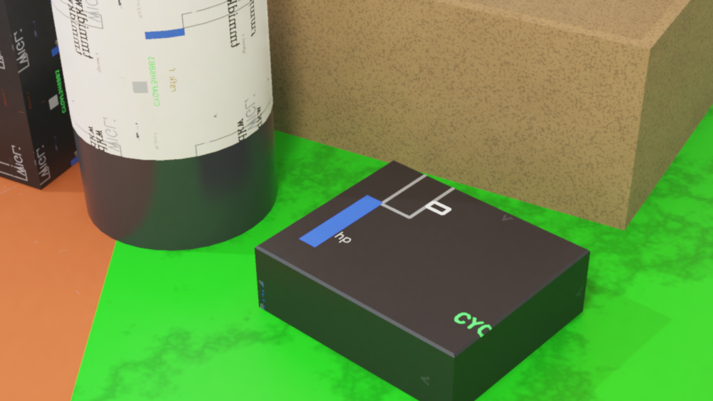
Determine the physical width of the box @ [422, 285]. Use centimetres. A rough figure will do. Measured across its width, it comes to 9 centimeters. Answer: 9 centimeters
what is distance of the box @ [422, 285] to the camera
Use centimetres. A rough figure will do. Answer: That's 41 centimeters.
